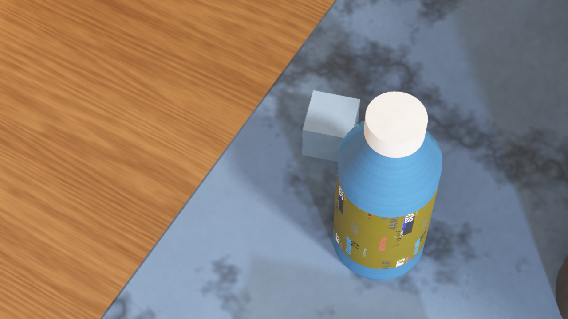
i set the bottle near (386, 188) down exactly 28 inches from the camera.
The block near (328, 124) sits 33.4 inches from the camera.
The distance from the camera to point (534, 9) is 37.5 inches.
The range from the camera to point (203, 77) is 82.1 inches.
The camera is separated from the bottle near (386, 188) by 28 inches.
